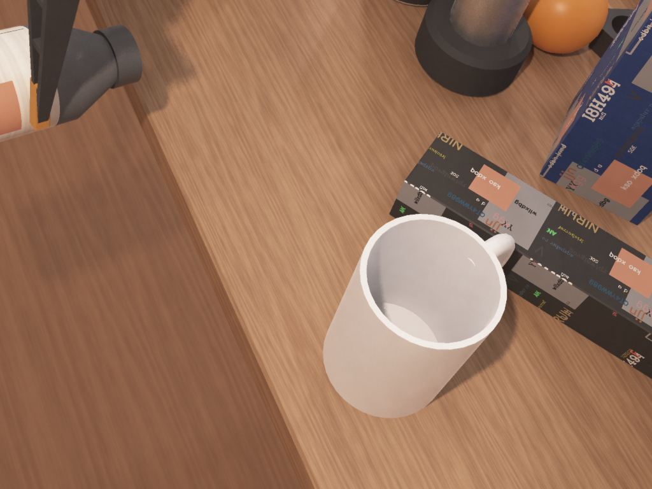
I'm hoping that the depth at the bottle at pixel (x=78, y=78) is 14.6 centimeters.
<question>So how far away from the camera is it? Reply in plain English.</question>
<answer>I'd estimate 38.8 centimeters.</answer>
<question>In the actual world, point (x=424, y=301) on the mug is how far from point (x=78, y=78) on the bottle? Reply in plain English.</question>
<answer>Straight line: 21.5 centimeters.</answer>
